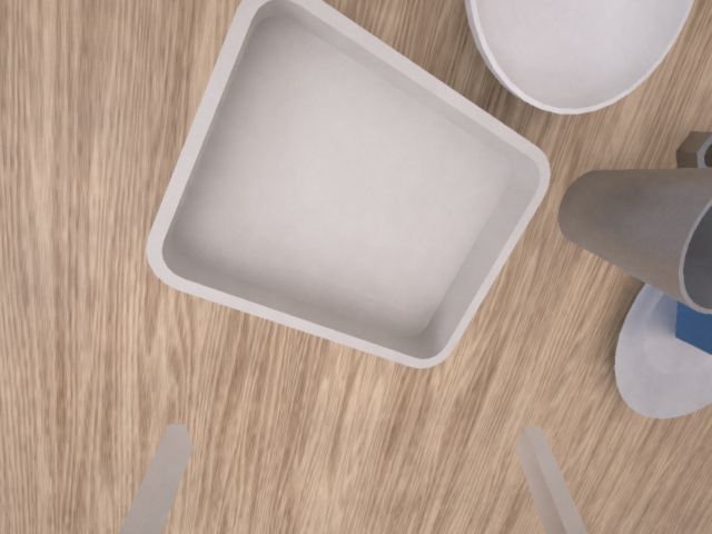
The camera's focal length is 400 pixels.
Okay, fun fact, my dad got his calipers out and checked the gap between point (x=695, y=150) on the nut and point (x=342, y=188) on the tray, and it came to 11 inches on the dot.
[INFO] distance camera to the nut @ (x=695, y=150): 12.1 inches
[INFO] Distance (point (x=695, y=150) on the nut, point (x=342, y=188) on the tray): 11 inches
